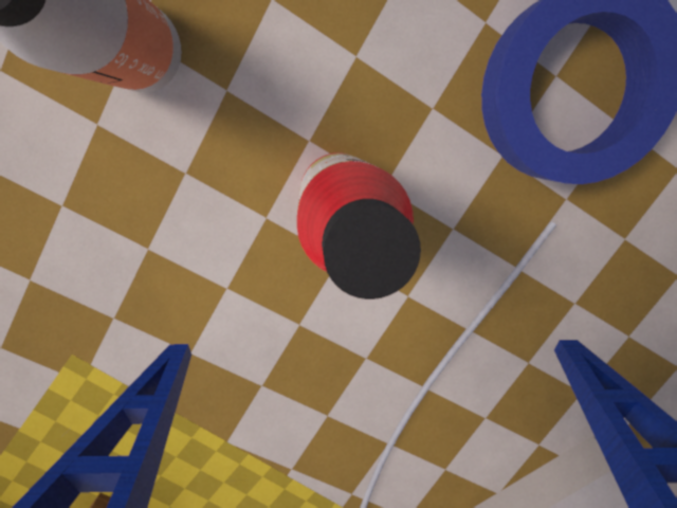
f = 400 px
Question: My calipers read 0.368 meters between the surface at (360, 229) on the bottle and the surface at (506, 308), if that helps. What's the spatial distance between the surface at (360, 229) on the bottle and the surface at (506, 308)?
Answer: 0.368 meters

